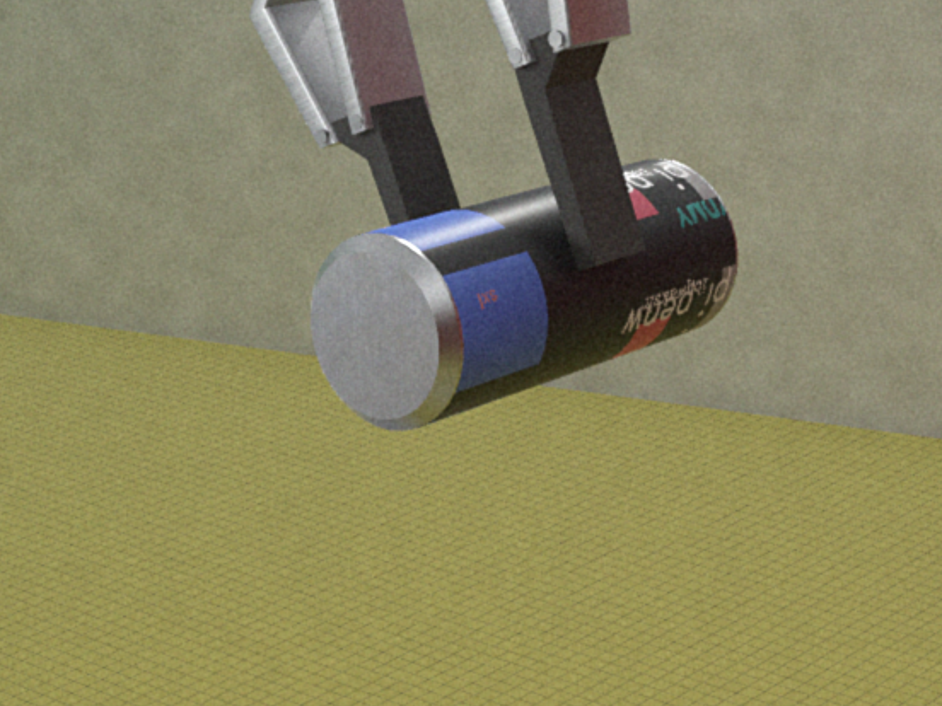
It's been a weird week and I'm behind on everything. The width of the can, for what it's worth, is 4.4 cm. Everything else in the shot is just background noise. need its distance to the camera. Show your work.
Actual size = 4.4 cm (as stated)
Opposite edges: (499, 198), (549, 381)
Apparent size = sqrt((549 - 499)**2 + (381 - 198)**2) = 190 px
Focal length ~ 2610 px
Depth = focal length * actual size / apparent size = 2610 * 4.4 / 190 = 60.4 cm
